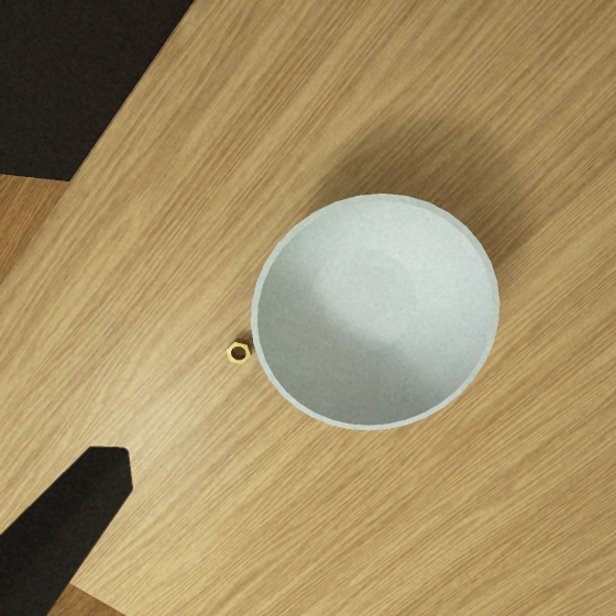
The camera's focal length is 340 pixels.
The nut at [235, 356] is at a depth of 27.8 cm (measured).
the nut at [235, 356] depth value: 27.8 cm.
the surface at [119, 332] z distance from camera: 27.7 cm.
